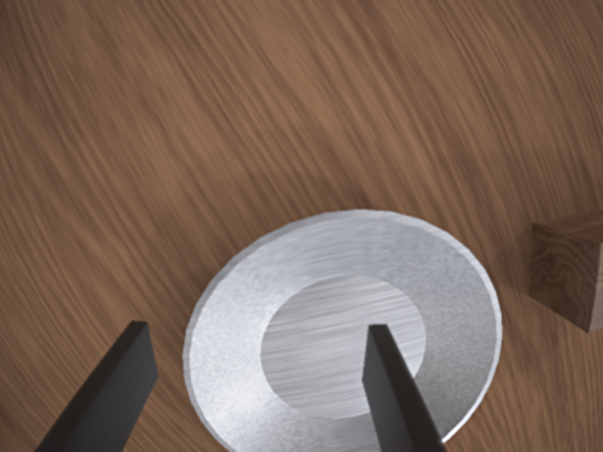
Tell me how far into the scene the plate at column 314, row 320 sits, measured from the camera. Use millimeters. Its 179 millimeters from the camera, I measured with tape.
179

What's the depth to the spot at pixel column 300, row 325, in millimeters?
179

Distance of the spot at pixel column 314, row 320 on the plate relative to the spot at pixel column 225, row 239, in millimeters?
61

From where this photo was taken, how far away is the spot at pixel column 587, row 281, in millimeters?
134

